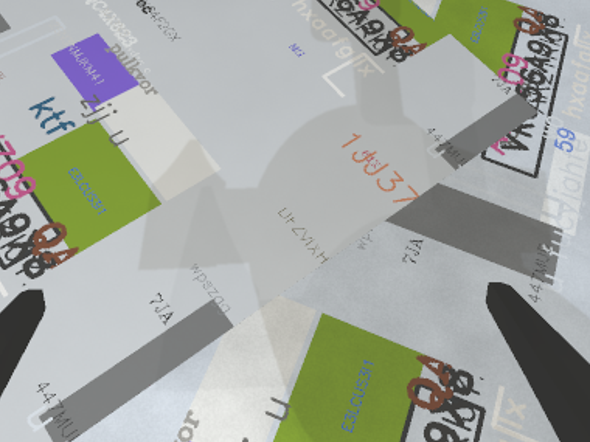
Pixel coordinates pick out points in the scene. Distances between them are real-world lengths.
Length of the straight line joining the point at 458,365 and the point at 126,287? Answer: I'd say 11.9 centimetres.
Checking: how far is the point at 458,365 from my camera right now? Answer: Its depth is about 22.4 centimetres.
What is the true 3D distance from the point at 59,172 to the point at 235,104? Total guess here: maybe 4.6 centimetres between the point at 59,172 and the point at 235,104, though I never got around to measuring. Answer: I'd say 7.6 centimetres.
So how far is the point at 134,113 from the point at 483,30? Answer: Close to 16.7 centimetres.
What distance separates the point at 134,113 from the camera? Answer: Depth: 25.8 centimetres.
